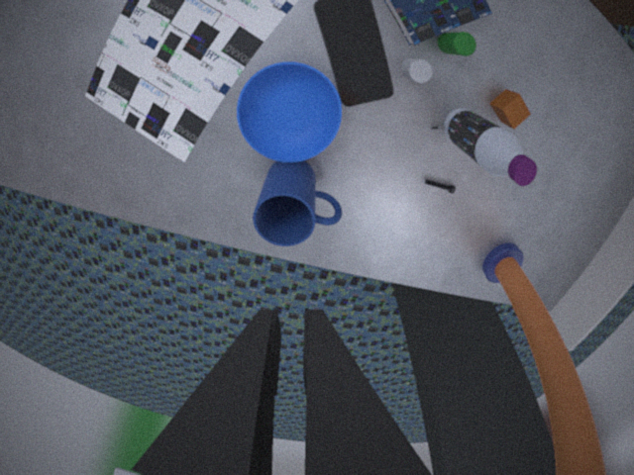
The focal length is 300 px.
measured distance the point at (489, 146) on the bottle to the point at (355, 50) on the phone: 7.7 in
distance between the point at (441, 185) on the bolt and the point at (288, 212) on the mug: 9.1 in
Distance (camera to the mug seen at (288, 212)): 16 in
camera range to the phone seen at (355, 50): 12.1 in
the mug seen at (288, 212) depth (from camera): 16 in
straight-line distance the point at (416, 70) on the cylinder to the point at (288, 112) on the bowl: 6.5 in
